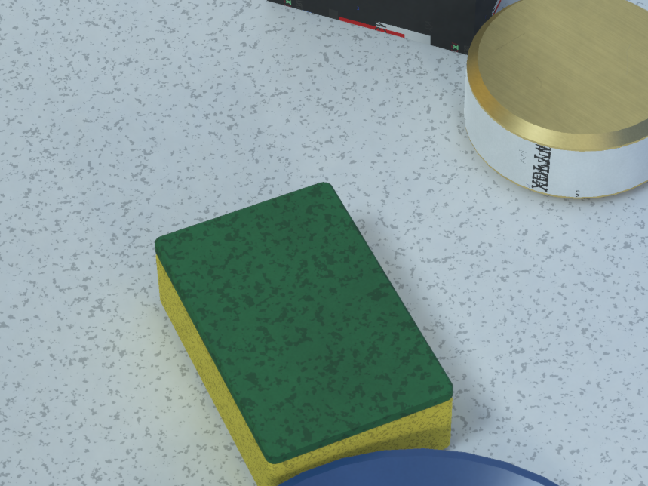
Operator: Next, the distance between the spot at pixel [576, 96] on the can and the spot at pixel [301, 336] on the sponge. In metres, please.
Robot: approx. 0.152 m
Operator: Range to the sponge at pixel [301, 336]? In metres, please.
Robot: approx. 0.821 m
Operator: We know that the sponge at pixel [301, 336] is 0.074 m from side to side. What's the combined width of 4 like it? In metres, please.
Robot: 0.296 m
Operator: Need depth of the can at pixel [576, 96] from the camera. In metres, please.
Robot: approx. 0.892 m
